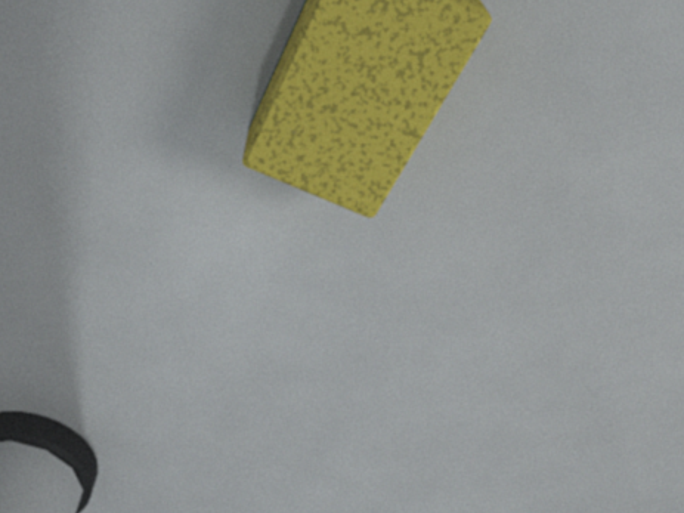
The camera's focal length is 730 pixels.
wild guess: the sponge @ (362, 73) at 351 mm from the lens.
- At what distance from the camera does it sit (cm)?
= 29.1
